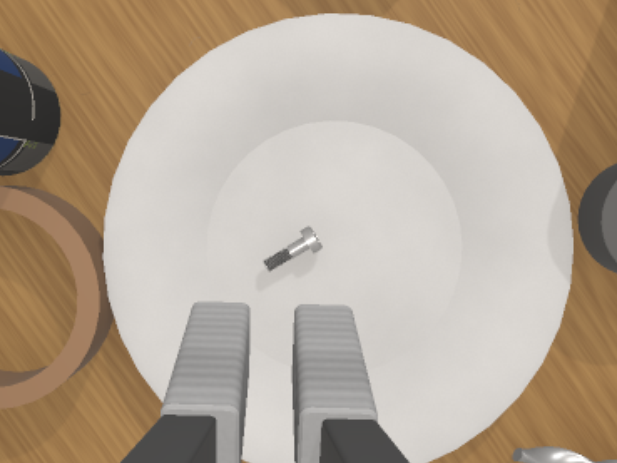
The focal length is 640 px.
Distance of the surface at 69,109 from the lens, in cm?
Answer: 28.1 centimetres.
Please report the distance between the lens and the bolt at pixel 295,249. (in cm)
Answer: 27.2 centimetres.
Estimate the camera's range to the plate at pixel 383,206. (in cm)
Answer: 27.9 centimetres.
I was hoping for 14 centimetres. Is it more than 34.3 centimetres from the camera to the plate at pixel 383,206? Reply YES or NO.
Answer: NO.
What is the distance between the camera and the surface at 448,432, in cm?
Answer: 27.3 centimetres.
